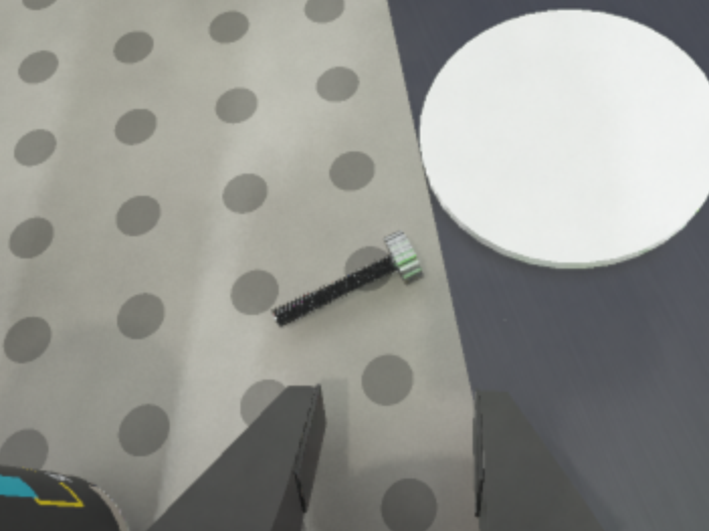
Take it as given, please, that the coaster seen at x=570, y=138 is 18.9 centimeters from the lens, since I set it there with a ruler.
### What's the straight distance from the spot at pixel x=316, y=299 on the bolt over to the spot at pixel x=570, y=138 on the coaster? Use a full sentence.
Going straight from the spot at pixel x=316, y=299 on the bolt to the spot at pixel x=570, y=138 on the coaster covers 9.6 centimeters.

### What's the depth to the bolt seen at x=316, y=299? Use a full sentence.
The z-distance from the camera to the bolt seen at x=316, y=299 is 17.7 centimeters.

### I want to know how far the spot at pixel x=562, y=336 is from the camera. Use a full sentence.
The distance from the camera to the spot at pixel x=562, y=336 is 16.7 centimeters.

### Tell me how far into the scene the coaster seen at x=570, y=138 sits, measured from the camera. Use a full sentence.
The camera sees the coaster seen at x=570, y=138 at a depth of 18.9 centimeters.

